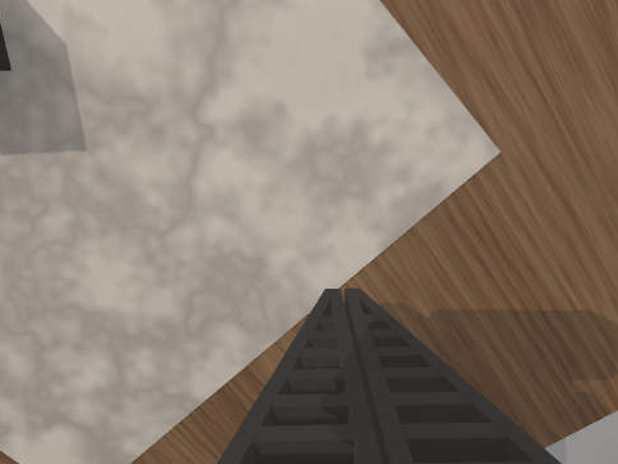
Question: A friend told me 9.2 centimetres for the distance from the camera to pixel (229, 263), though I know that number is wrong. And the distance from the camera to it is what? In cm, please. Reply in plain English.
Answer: Looks like 18 centimetres.

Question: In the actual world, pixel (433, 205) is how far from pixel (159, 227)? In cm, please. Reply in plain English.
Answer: My estimate is 10.5 centimetres.

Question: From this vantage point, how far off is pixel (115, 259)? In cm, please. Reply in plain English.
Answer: About 17.8 centimetres.

